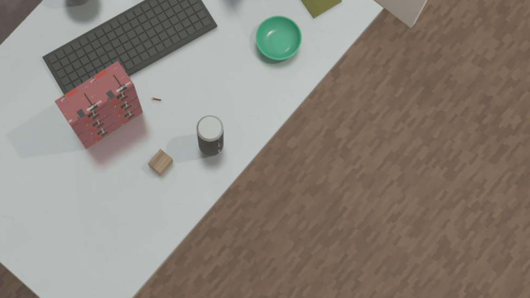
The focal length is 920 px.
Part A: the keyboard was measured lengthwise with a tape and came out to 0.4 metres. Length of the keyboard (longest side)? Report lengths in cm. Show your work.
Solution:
Actual span = 40.0 cm, as given
Answer: 40.0 cm
